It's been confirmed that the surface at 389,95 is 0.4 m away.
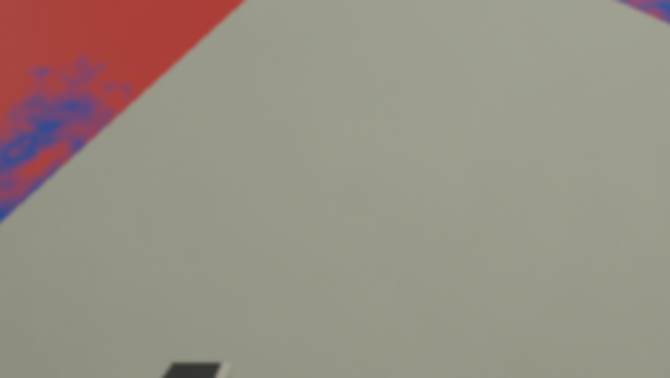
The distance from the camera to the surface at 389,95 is 0.4 m.
